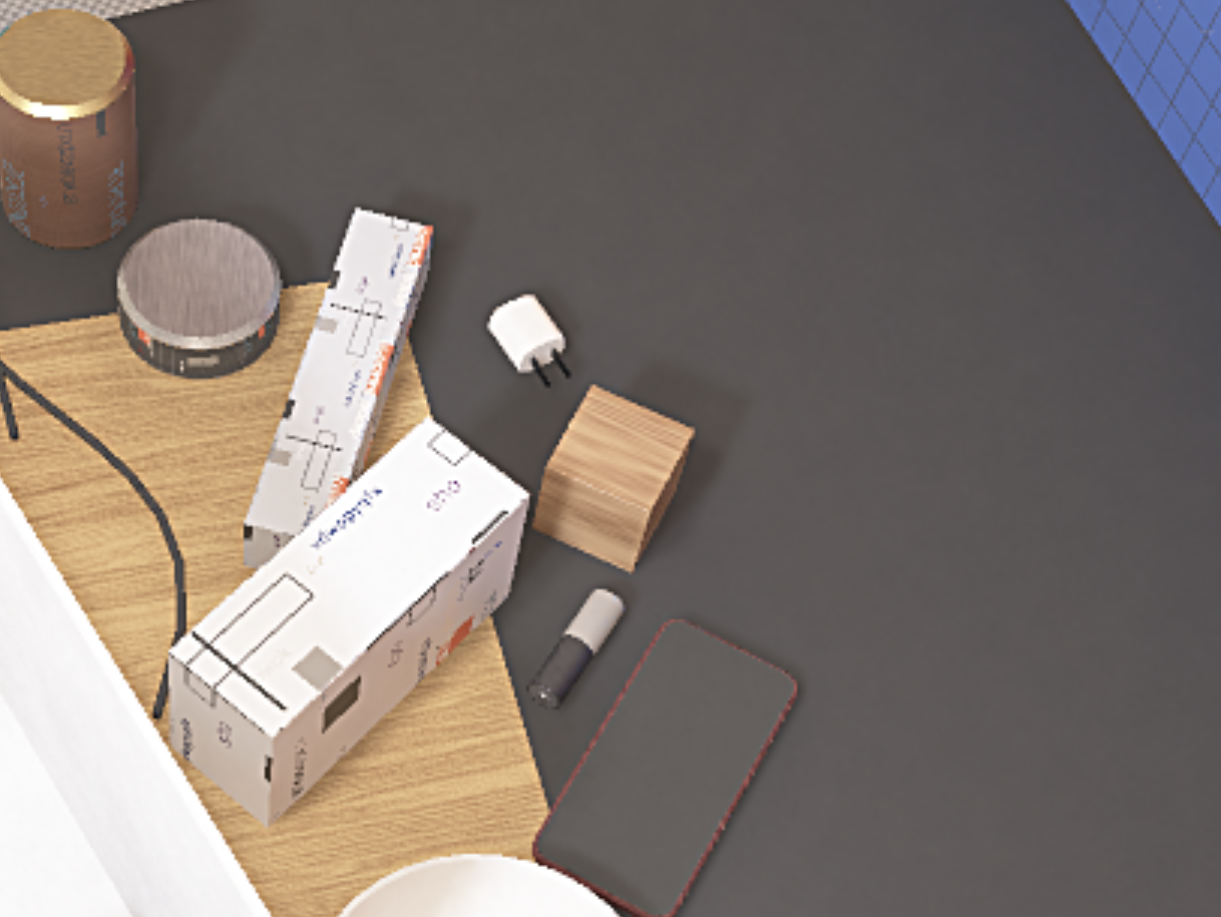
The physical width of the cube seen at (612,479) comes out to 5.9 cm.
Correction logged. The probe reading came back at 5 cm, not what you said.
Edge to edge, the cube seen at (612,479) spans 5 cm.
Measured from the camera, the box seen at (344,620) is 91.1 cm away.
